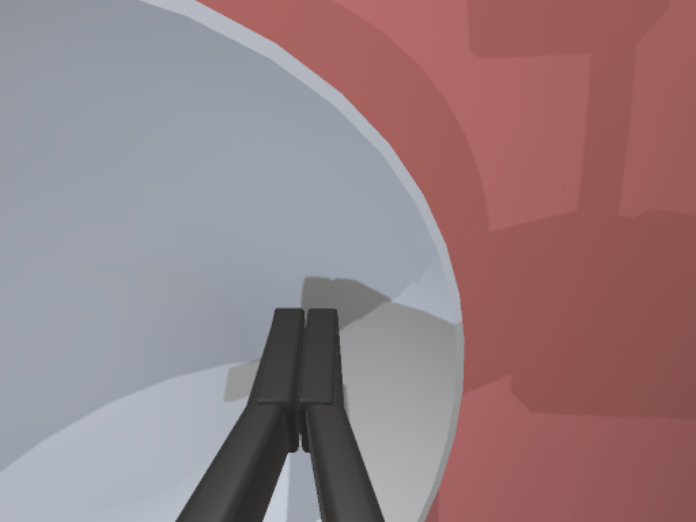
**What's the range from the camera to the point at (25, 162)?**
78 mm

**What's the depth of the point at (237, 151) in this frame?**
91 mm

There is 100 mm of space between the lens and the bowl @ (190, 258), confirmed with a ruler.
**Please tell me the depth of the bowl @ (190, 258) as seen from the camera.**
100 mm

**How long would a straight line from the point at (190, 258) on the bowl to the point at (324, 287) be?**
38 mm

